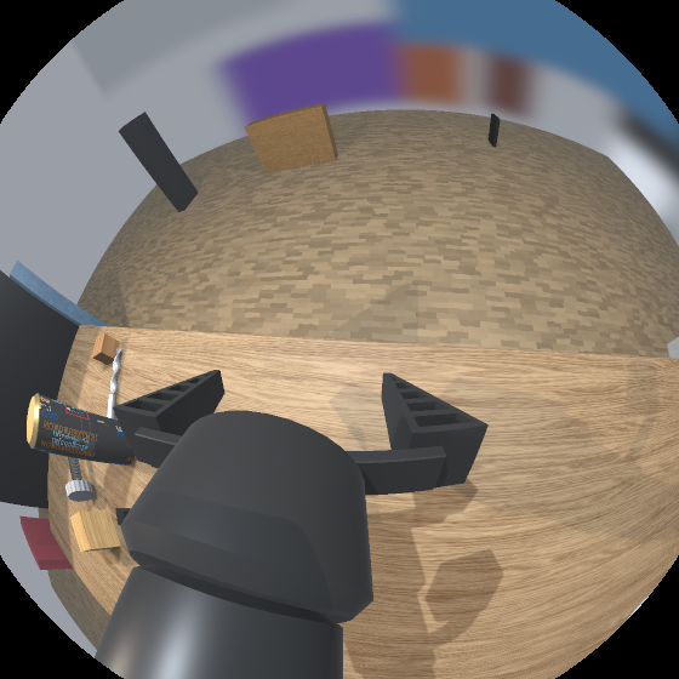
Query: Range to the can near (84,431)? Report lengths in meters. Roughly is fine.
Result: Approx. 0.14 metres.
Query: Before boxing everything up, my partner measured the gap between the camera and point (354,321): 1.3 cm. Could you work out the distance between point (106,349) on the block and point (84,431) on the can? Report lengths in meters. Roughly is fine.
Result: Approx. 0.16 metres.
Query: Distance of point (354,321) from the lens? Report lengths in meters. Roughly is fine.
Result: That 1.3 cm doesn't fit this picture. I'd estimate 1.26 metres.
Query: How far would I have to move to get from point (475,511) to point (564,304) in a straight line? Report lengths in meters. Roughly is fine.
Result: Approx. 1.56 metres.
